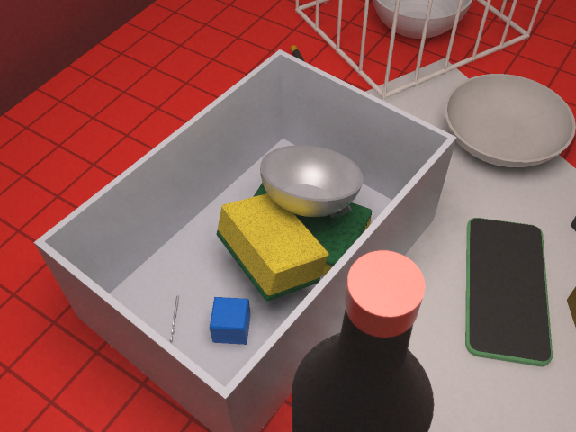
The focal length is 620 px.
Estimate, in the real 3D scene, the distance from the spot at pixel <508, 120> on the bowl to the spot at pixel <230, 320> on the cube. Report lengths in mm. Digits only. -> 410
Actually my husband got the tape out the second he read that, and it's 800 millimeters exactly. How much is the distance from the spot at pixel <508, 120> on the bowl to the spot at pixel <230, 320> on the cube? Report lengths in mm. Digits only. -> 800
